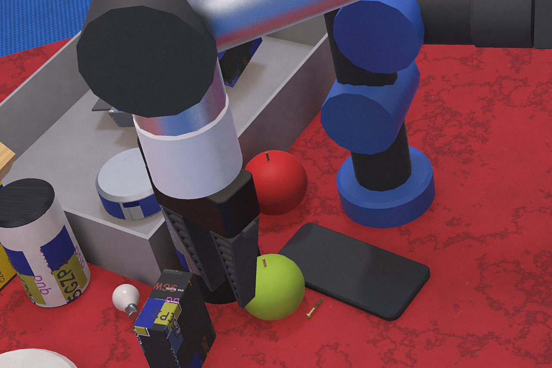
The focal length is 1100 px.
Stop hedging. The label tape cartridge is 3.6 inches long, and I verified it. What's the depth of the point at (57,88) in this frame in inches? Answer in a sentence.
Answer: Along the camera's viewing axis, the point at (57,88) is 51.5 inches out.
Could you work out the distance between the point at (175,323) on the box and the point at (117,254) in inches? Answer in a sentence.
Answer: The Euclidean distance from the point at (175,323) on the box to the point at (117,254) measures 6.5 inches.
